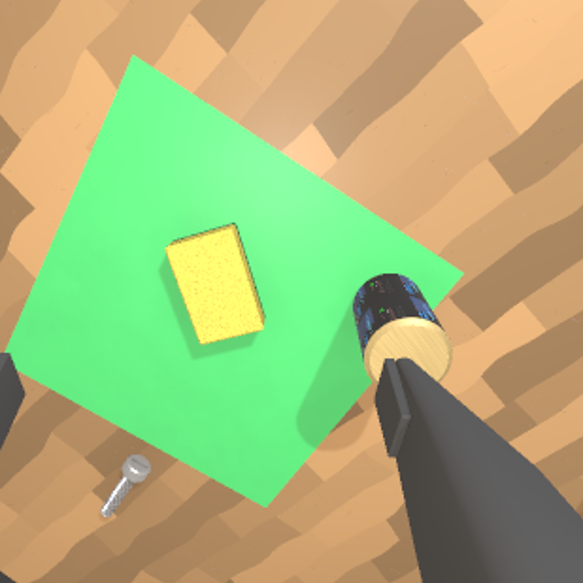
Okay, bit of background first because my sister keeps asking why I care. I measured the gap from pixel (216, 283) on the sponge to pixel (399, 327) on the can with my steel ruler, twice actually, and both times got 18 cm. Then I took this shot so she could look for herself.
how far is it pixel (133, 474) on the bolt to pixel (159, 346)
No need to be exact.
approximately 16 cm
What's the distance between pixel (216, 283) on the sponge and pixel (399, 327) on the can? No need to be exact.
18 cm
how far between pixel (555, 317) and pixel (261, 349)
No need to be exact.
approximately 29 cm
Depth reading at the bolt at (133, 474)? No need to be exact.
approximately 56 cm
